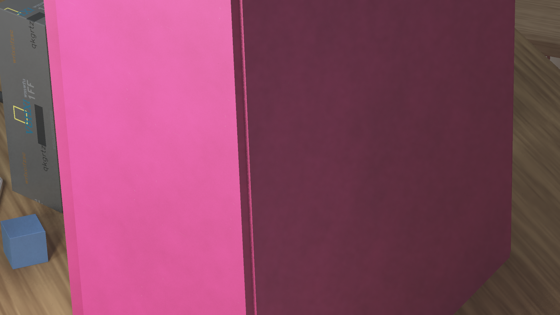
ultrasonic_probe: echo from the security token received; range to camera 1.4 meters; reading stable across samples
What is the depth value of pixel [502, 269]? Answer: About 2.11 meters
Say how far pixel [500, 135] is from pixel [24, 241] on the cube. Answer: About 0.44 meters
